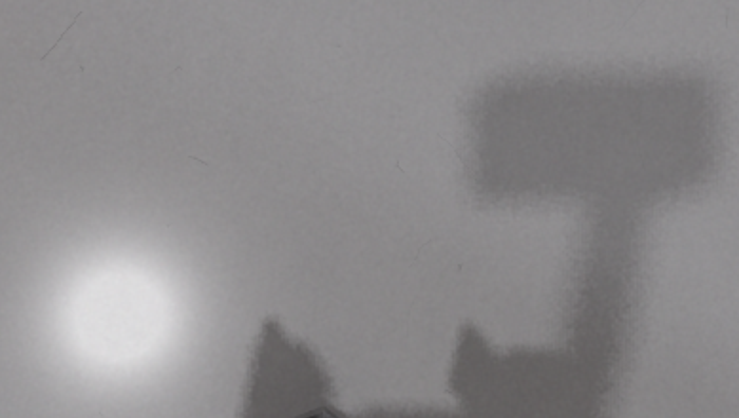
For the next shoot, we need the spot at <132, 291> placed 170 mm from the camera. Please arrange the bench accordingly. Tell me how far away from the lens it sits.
approximately 227 mm
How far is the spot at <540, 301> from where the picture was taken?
approximately 239 mm
